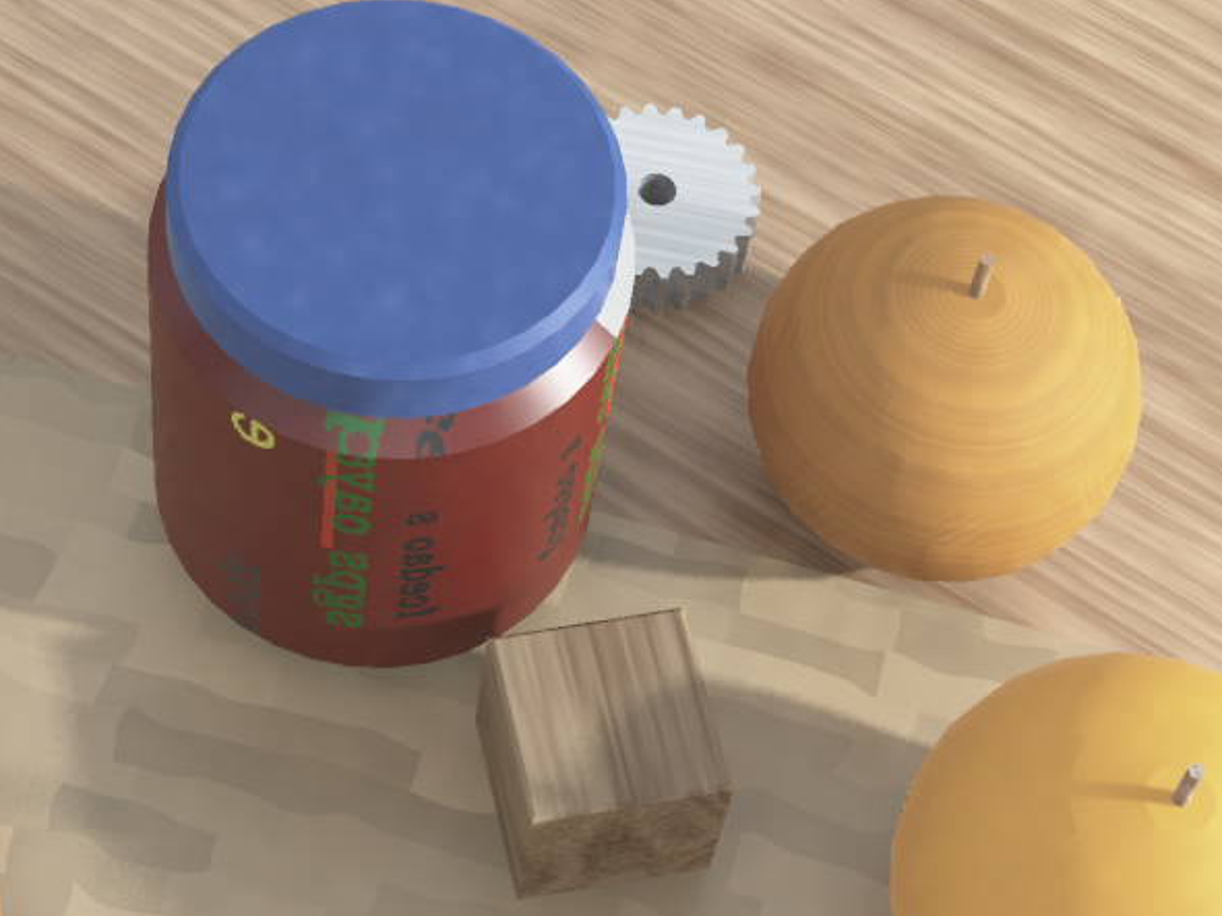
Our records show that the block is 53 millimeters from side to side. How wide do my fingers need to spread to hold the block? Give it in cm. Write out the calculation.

Actual span ≈ 5.3 cm (as stated)
There's nothing to calculate: the width is 5.3 cm.
